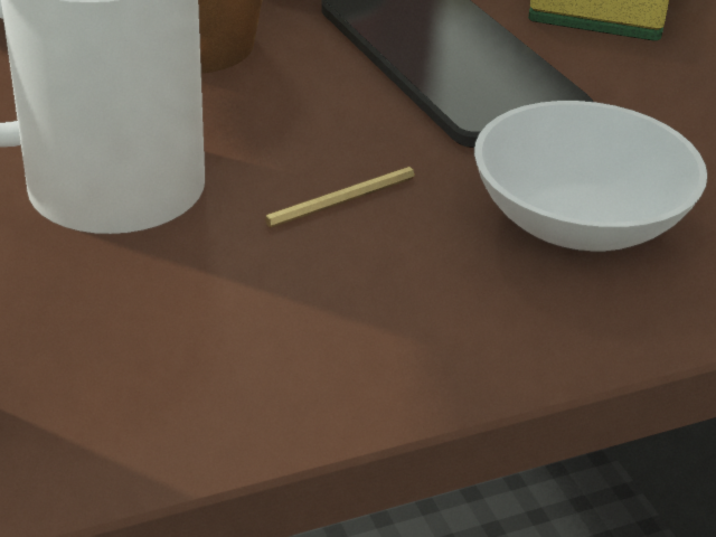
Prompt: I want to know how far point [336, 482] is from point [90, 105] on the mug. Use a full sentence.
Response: The Euclidean distance from point [90, 105] on the mug to point [336, 482] measures 17.2 cm.

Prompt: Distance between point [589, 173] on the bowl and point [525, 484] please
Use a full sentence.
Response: Taking depth into account, point [589, 173] on the bowl and point [525, 484] are 97.3 cm apart.

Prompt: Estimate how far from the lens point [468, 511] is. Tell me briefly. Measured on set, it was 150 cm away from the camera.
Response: The distance between the lens and point [468, 511] is 150 cm.

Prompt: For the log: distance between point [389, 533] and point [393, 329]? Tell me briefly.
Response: The Euclidean distance from point [389, 533] to point [393, 329] measures 100.4 cm.

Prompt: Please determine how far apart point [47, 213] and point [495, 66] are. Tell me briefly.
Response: As the crow flies, point [47, 213] to point [495, 66] is 23.8 cm.

